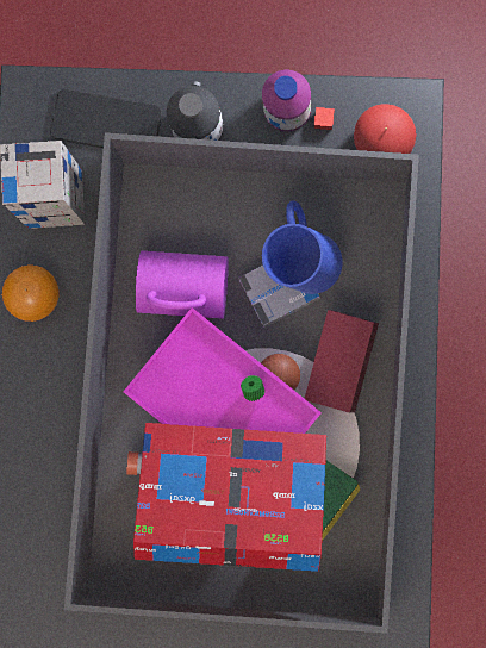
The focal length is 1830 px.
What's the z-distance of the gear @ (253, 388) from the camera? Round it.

The depth of the gear @ (253, 388) is 2.3 m.

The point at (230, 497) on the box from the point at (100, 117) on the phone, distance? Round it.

The direct distance between the point at (230, 497) on the box and the point at (100, 117) on the phone works out to 0.6 m.

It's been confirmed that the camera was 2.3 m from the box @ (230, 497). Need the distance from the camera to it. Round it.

The distance between the lens and the box @ (230, 497) is 2.3 m.

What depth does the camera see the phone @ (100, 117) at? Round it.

The depth of the phone @ (100, 117) is 2.5 m.

